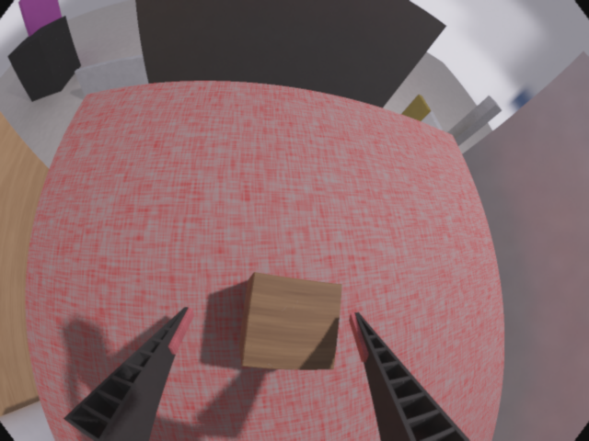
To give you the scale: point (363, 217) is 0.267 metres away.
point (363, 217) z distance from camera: 0.267 metres
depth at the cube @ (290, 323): 0.14 metres
